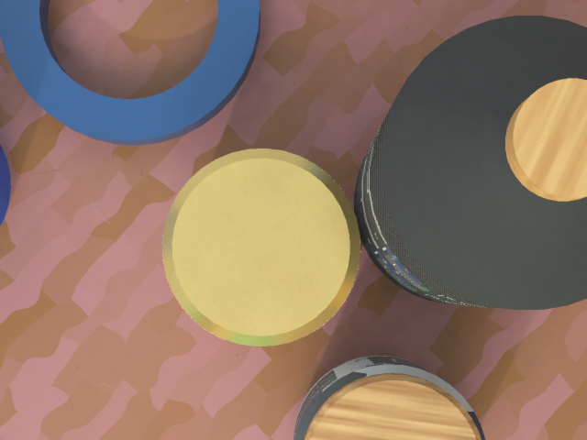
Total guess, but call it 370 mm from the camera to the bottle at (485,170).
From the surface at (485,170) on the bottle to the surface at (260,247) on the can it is 182 mm.
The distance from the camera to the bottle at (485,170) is 447 mm.
